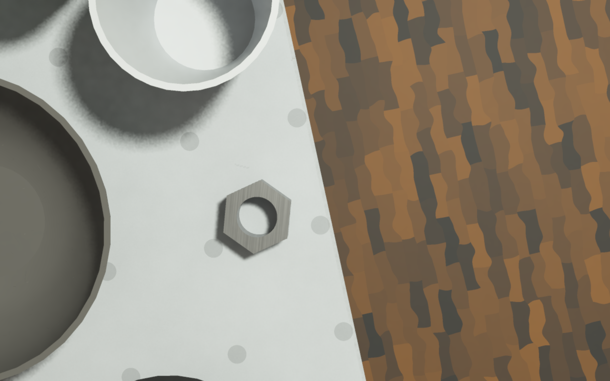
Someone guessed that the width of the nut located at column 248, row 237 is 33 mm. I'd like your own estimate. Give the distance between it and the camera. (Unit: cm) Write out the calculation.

Physical size ≈ 3.7 cm
Opposite edges: (223, 232), (291, 201)
Size in the image = √((291 − 223)² + (232 − 201)²) = 75 px
Focal length ≈ 990 px
Distance = focal length × physical size ÷ size in the image = 990 × 3.7 ÷ 75 = 48.8 cm
